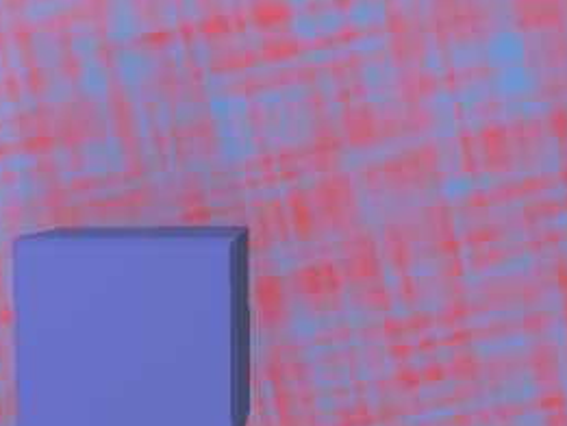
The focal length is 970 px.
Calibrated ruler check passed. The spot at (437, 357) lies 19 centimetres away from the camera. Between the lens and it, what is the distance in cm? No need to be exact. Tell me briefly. From what you told me, 19 centimetres.
